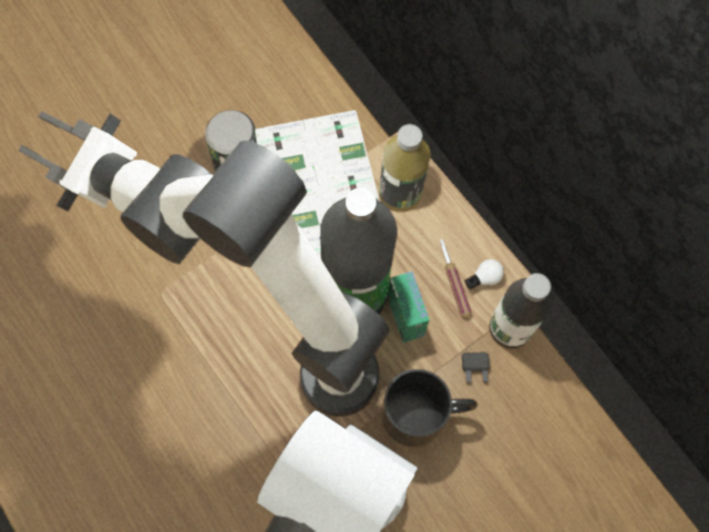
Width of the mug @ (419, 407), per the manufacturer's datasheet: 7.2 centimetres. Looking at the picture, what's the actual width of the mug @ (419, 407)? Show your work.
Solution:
Physical size = 7.2 cm (as stated)
Answer: 7.2 cm
